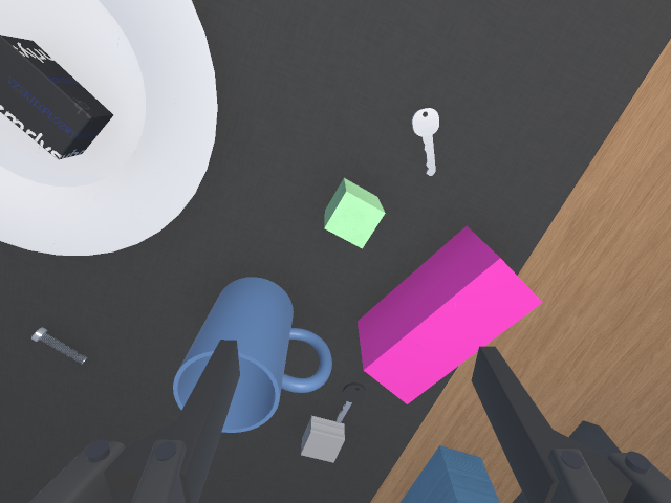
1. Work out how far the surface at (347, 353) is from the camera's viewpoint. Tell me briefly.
About 0.366 m.
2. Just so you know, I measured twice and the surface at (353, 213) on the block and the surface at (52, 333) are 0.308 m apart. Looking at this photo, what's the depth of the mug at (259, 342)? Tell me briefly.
0.256 m from the camera.
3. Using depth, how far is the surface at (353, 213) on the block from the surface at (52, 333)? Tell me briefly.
From what you told me, 0.308 m.
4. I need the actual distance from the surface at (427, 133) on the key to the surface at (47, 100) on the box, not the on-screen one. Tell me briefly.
Straight line: 0.259 m.
